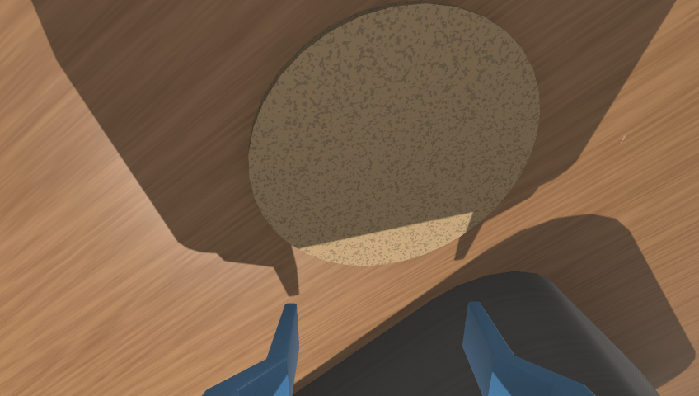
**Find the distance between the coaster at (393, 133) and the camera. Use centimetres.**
11.5 centimetres.

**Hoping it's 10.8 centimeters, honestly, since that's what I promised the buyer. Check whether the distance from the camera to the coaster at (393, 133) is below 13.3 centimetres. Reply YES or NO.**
YES.

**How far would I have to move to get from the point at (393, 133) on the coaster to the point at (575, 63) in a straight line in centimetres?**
Looks like 6.2 centimetres.

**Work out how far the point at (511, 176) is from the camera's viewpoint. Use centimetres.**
Estimated at 13.8 centimetres.

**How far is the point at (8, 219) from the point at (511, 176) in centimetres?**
Roughly 16.3 centimetres in a straight line.

